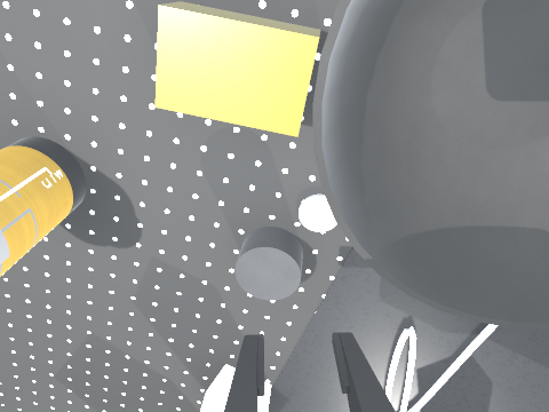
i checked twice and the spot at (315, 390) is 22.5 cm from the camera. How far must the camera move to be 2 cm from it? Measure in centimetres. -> That would be 20.5 cm.
